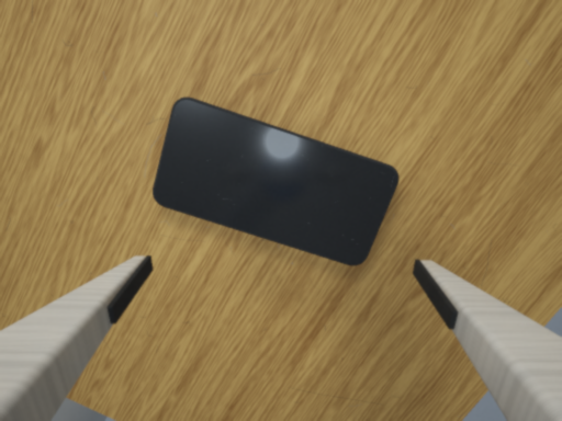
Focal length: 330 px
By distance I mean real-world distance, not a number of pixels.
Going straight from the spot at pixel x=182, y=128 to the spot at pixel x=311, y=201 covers 9.8cm.
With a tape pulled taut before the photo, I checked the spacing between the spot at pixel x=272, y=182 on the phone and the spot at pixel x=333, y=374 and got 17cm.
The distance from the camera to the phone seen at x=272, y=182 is 23.2cm.
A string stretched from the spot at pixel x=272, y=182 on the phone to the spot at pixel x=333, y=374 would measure 17cm.
